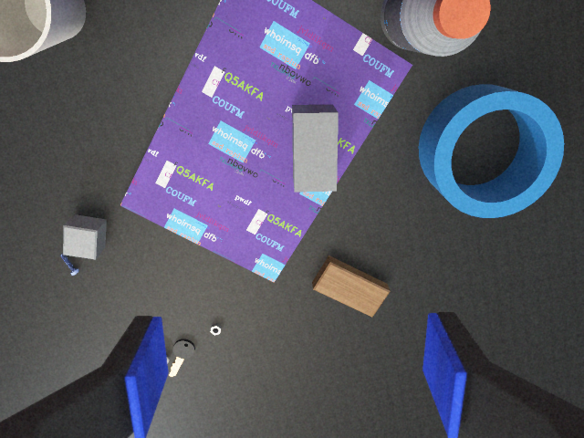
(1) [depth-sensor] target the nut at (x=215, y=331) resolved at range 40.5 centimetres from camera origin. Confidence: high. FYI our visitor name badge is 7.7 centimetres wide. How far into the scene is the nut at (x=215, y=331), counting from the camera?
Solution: It's 40.5 centimetres away.
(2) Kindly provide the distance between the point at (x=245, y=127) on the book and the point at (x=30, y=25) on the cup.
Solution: I get 14.7 centimetres.
